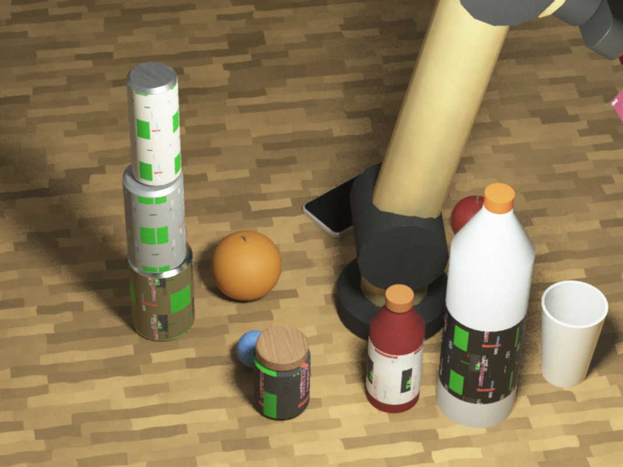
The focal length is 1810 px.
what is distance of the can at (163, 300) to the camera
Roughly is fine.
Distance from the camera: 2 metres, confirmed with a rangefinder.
2 metres
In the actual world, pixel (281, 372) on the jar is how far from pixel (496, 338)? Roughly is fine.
0.2 metres
